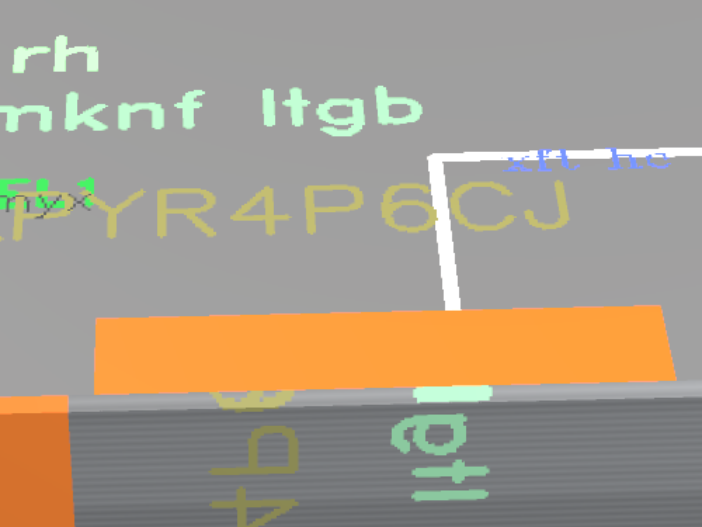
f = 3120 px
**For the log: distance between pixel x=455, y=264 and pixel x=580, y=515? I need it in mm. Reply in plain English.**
approx 20 mm

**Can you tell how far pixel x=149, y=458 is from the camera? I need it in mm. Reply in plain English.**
211 mm, roughly.

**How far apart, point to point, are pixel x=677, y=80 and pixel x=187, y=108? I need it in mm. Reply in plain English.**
Around 38 mm, point to point.

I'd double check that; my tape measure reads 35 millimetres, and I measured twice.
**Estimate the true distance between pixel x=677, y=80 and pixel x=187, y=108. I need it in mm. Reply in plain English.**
The stated value is 35 mm.

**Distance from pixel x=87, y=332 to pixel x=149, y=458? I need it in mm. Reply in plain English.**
I get 9 mm.

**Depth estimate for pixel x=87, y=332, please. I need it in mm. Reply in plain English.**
It's 199 mm away.

